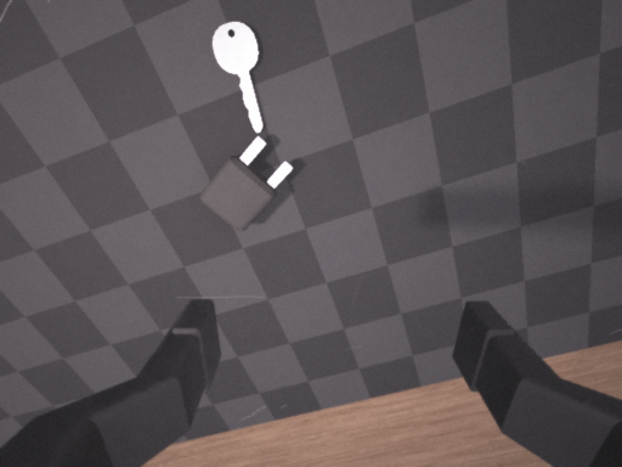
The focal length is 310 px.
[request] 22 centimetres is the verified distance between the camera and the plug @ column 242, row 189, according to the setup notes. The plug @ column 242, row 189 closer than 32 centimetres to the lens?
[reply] yes
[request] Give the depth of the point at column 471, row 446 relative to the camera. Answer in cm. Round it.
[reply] approximately 174 centimetres
